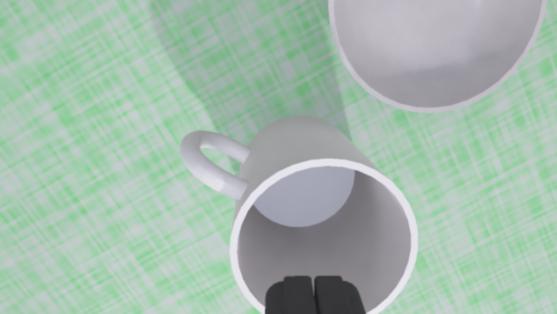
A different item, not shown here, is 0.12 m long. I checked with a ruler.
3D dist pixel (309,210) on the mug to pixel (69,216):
0.166 m
